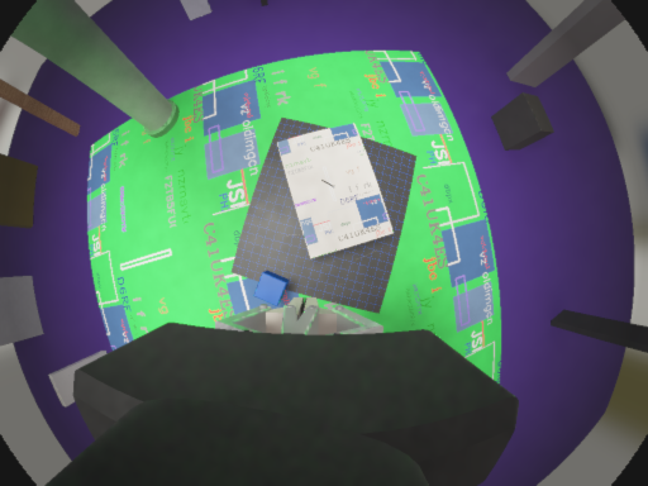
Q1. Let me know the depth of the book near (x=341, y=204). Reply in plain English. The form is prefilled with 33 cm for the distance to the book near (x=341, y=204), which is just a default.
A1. I'd estimate 35.5 cm.

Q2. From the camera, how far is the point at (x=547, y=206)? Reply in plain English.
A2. Approximately 104.9 cm.

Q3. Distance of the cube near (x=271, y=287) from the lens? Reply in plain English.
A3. 33.8 cm or so.

